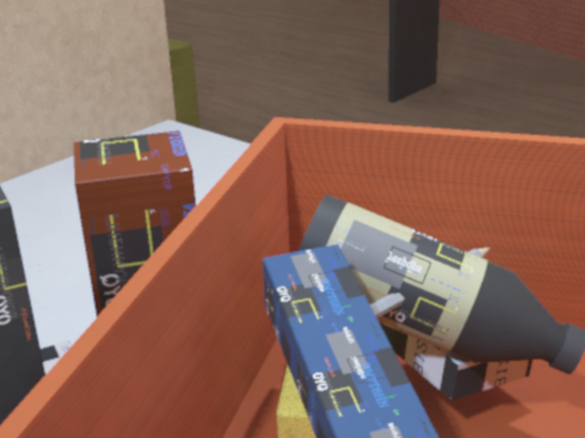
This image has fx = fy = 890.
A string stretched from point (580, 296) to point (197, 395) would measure 303 millimeters.
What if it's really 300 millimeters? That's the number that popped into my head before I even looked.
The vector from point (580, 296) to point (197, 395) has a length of 303 millimeters.
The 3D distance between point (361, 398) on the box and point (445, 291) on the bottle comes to 133 millimeters.
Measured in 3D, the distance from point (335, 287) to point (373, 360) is 58 millimeters.
